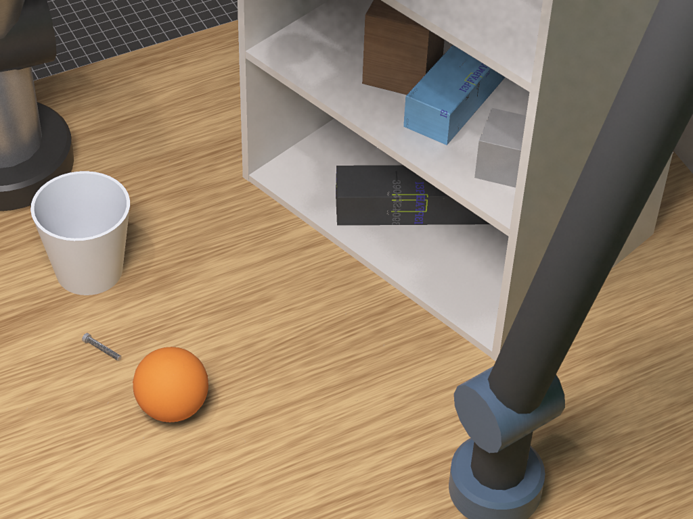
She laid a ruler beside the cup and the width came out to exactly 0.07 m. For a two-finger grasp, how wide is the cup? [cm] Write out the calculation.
Physical size ≈ 7.0 cm (your figure)
So the width is 7.0 cm.
